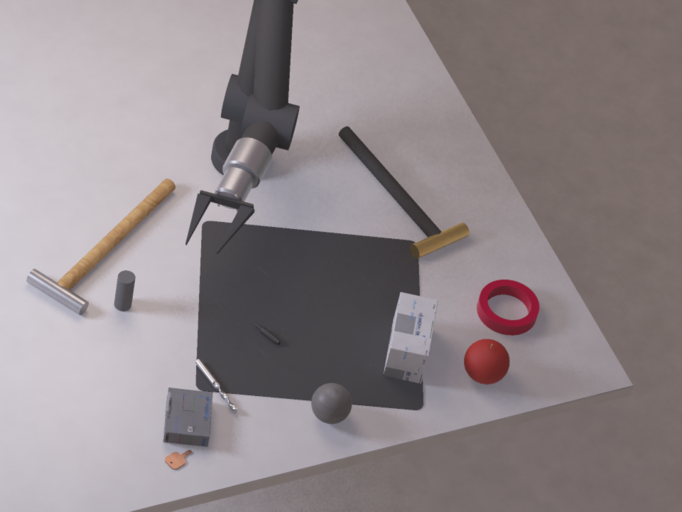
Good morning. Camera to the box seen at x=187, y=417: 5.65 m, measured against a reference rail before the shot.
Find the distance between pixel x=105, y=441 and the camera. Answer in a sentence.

The depth is 5.62 m.

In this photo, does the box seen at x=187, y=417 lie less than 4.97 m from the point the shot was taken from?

No.

